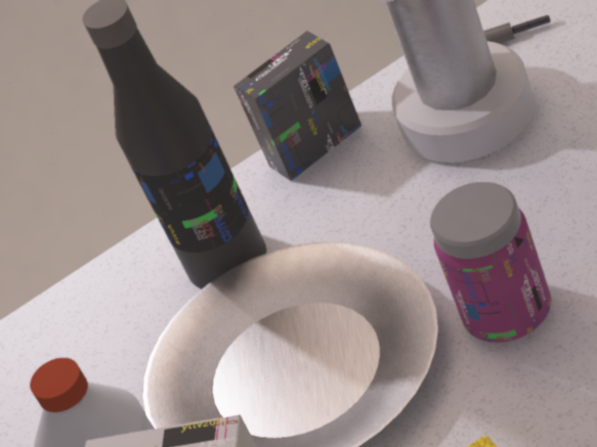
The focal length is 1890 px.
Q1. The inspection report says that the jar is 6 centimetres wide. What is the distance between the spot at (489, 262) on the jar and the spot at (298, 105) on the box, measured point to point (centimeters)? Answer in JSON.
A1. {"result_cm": 26.4}

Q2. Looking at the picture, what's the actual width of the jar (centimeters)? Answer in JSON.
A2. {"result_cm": 6}

